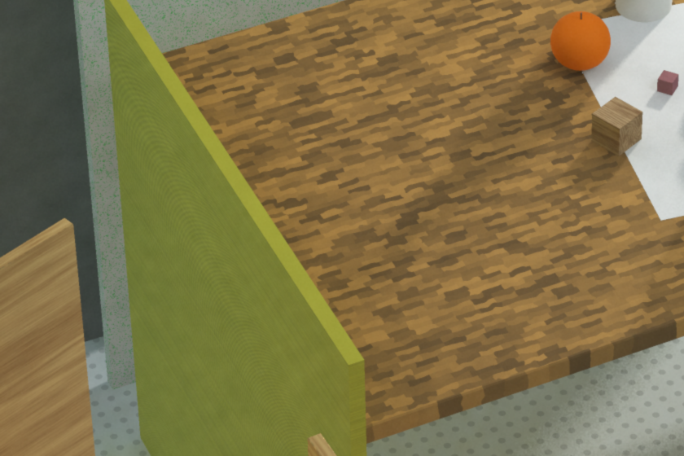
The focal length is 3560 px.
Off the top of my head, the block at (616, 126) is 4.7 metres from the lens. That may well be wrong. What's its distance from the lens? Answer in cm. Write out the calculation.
Actual size ≈ 7.2 cm
Opposite edges: (593, 113), (640, 139)
Apparent size = √((640 − 593)² + (139 − 113)²) = 54 px
Distance = focal length × actual size / apparent size = 3560 × 7.2 / 54 = 474.7 cm
